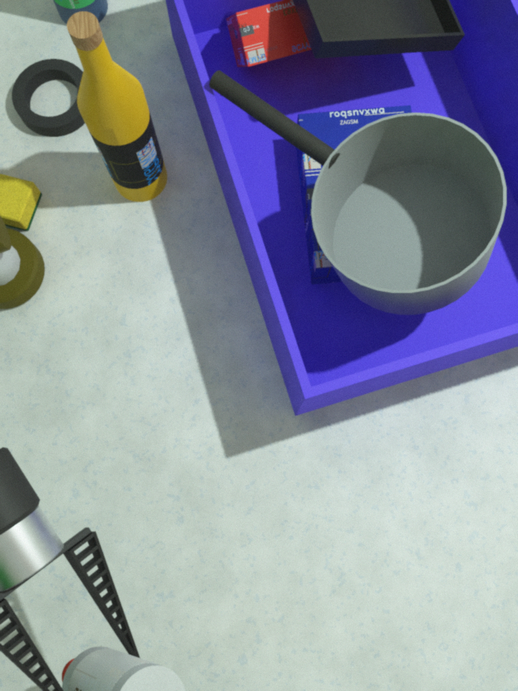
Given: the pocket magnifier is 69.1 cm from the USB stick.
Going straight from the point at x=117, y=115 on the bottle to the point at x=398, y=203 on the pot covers 34.9 cm.
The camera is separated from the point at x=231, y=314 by 83.7 cm.
